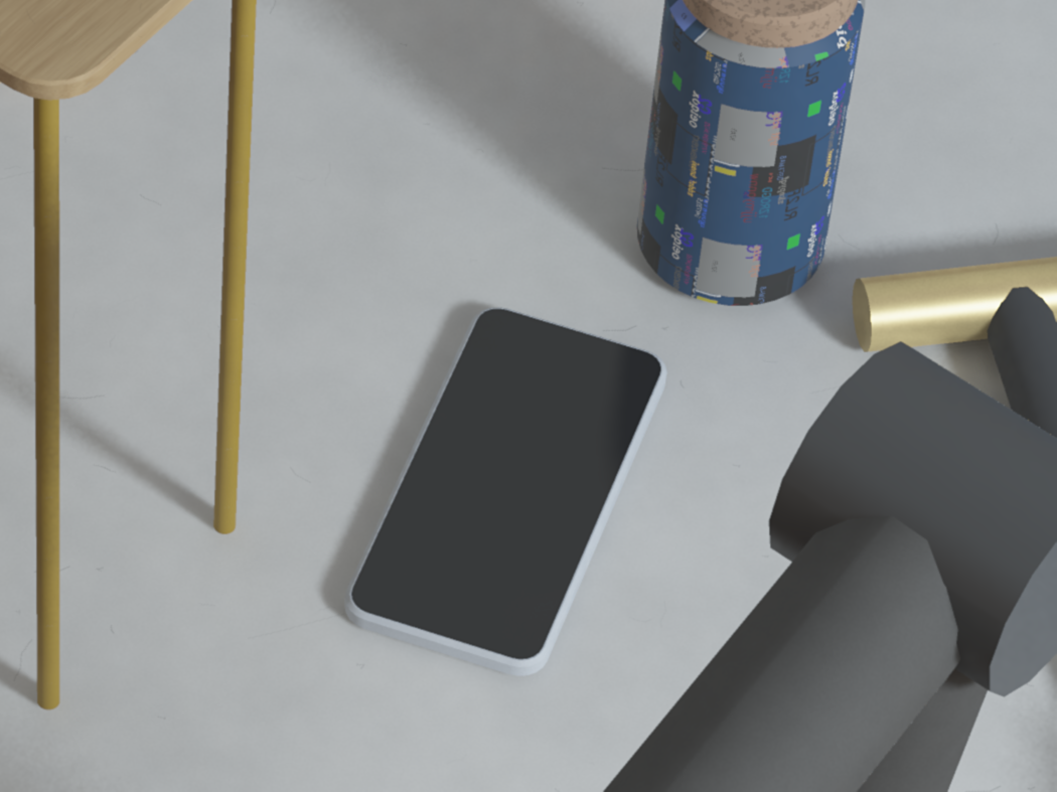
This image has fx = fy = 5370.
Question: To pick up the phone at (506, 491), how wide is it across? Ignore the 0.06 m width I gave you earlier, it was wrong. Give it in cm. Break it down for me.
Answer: Depth ~ 185.7 cm
Endpoints: (412, 449), (602, 531)
Apparent size = sqrt((602 - 412)**2 + (531 - 449)**2) = 207 px
Real size = depth * apparent size / focal length = 185.7 * 207 / 5370 = 7.2 cm
